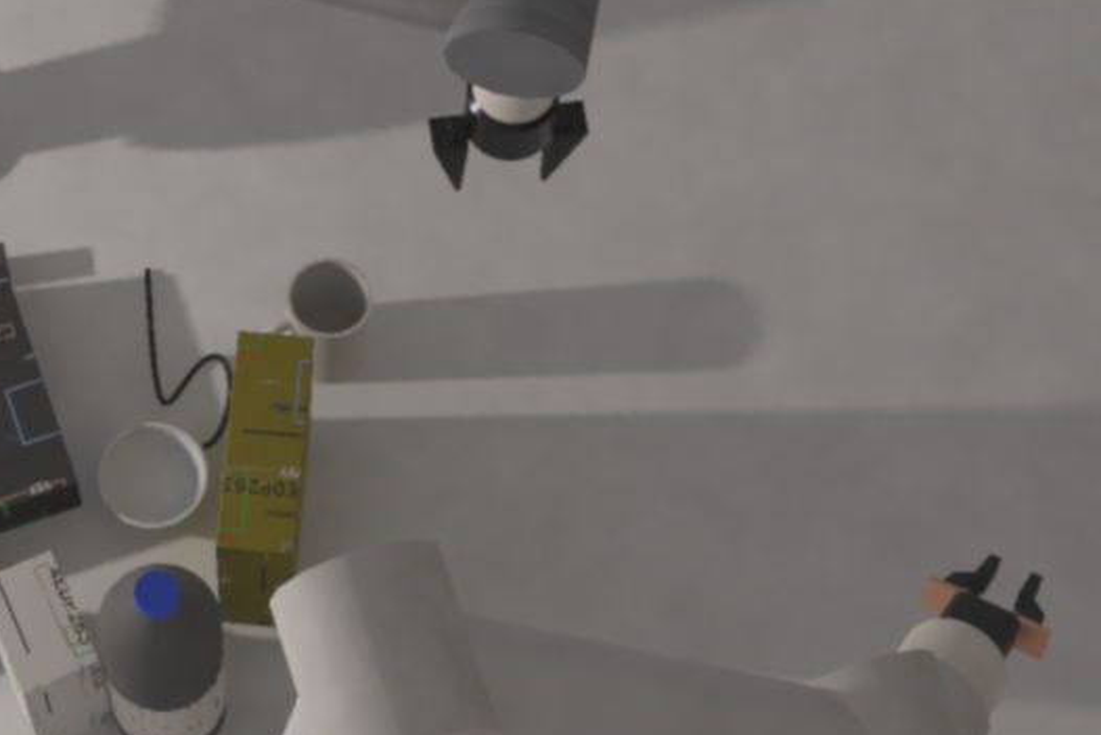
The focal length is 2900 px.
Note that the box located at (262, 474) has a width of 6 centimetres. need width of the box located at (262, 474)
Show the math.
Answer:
True size = 6.0 cm (from the question)
So the width is 6.0 cm.
